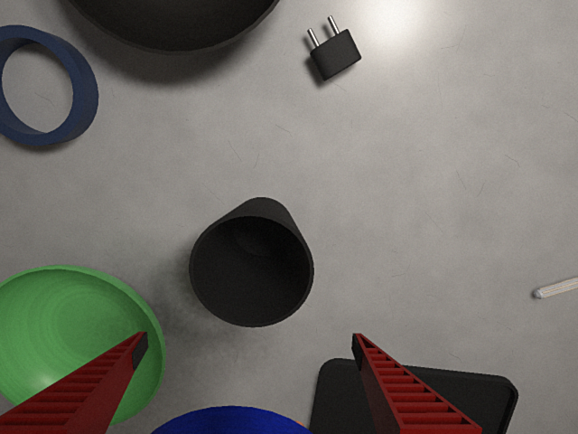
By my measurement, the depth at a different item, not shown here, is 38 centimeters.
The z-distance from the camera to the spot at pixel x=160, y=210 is 35.4 centimeters.
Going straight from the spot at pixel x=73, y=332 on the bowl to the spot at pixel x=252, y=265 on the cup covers 21.3 centimeters.
